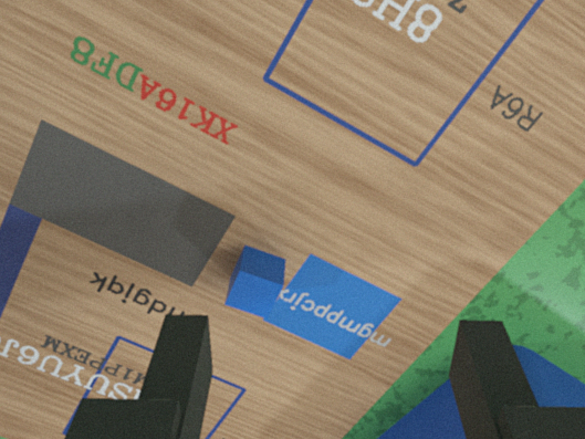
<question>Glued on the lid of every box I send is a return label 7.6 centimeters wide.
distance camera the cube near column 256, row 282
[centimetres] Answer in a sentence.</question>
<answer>The cube near column 256, row 282 sits 27.7 cm from the camera.</answer>
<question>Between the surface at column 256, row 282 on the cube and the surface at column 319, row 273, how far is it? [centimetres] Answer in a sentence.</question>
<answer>As the crow flies, the surface at column 256, row 282 on the cube to the surface at column 319, row 273 is 3.9 cm.</answer>
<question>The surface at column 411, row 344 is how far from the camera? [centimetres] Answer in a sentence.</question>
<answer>The z-distance from the camera to the surface at column 411, row 344 is 32.3 cm.</answer>
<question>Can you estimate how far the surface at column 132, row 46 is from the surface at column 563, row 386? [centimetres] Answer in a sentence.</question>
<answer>The surface at column 563, row 386 and the surface at column 132, row 46 are 27.7 cm apart.</answer>
